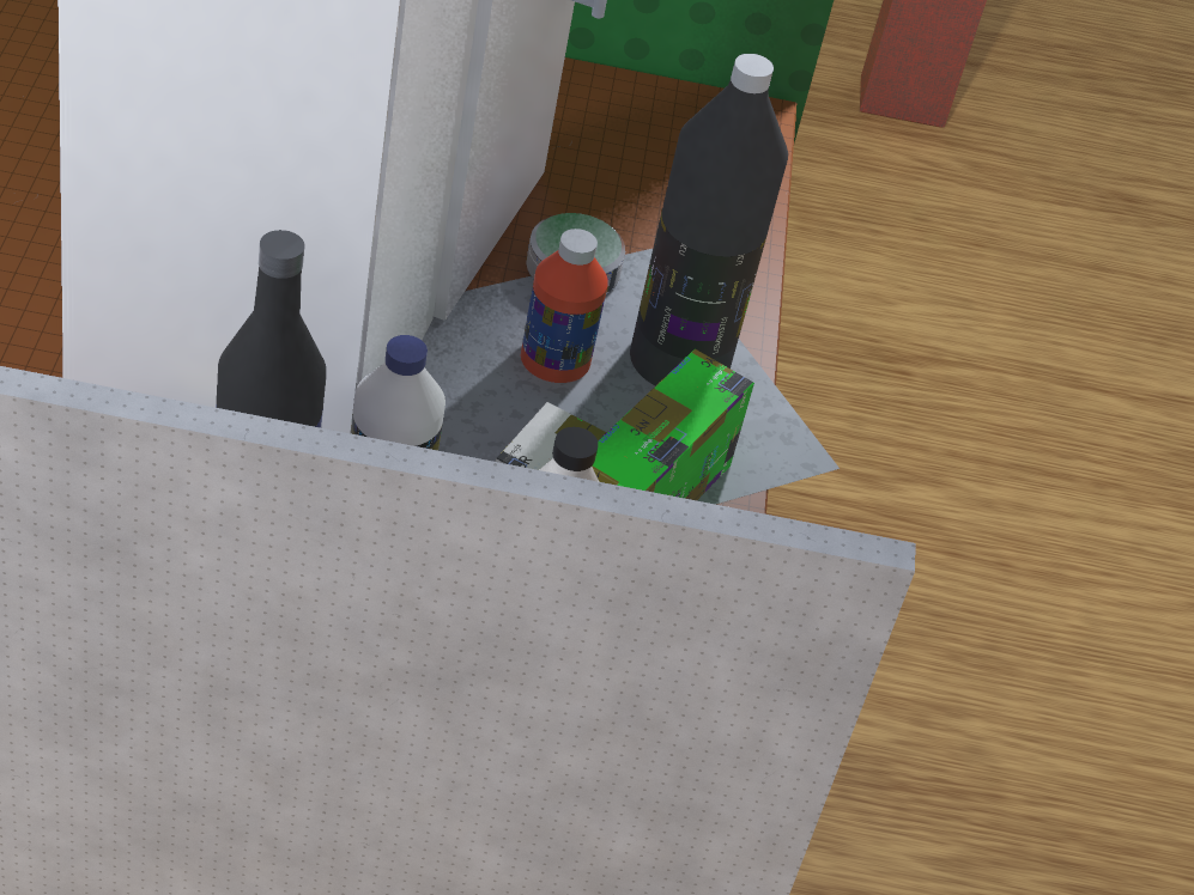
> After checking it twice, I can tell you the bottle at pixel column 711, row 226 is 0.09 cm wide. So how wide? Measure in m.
About 0.09 m, going by the photo. Is 0.09 cm a typo?
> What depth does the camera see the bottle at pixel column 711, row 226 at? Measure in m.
1.72 m
